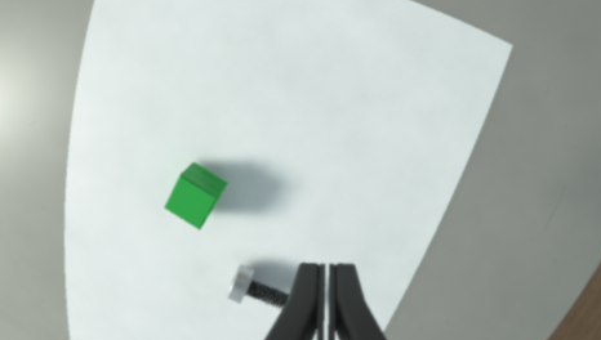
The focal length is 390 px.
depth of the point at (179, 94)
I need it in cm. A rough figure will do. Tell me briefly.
Relative to the camera, the point at (179, 94) sits at a depth of 20 cm.
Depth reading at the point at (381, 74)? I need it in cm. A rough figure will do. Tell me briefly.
The point at (381, 74) is at a depth of 19 cm.
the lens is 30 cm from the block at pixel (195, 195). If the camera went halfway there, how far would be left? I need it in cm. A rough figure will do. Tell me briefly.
It works out to 15 cm.
